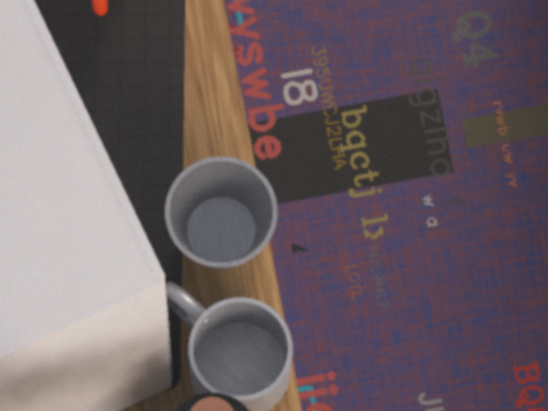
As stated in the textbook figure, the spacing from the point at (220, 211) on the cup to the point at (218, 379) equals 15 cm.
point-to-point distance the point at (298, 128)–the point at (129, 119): 95 cm.
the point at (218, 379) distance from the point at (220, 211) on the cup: 15 cm.
